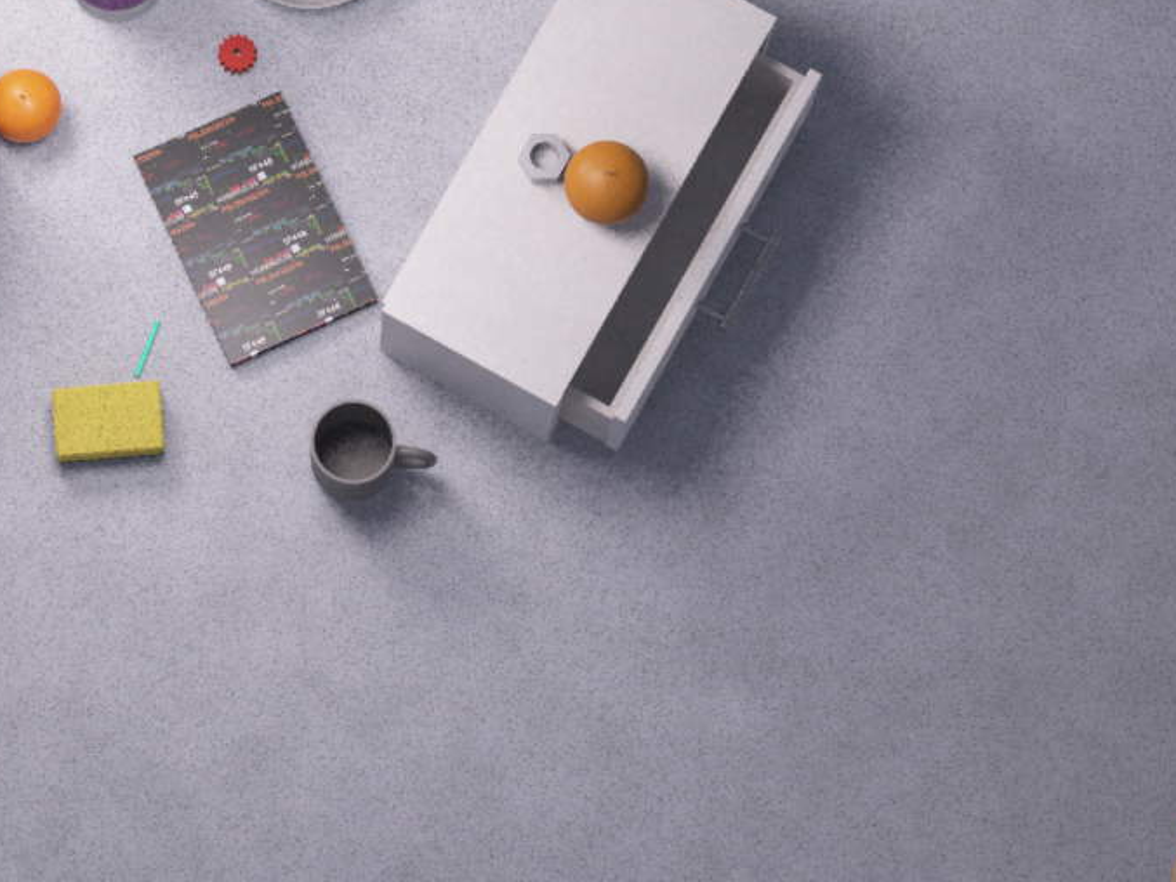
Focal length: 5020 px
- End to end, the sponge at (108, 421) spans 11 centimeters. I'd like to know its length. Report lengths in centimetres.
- 11 centimetres
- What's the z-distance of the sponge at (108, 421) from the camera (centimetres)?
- About 505 centimetres
